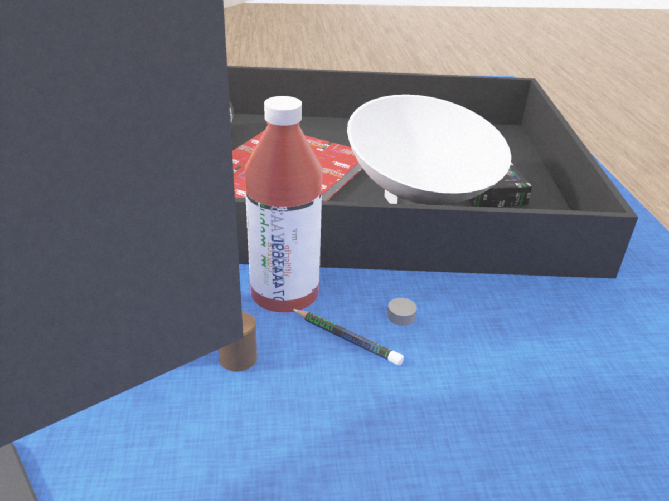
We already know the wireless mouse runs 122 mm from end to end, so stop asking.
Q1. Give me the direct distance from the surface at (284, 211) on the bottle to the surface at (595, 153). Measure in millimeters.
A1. 2618 mm.

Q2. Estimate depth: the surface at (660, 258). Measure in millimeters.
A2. 687 mm.

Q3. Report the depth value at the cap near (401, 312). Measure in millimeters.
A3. 576 mm.

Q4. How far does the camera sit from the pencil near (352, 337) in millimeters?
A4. 551 mm.

